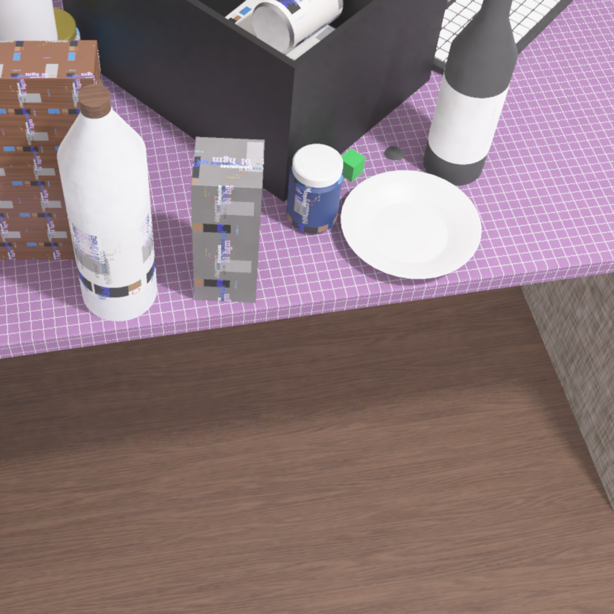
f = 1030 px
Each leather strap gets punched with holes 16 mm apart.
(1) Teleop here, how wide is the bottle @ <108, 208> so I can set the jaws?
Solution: 84 mm.
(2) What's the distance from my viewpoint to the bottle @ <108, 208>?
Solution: 1025 mm.
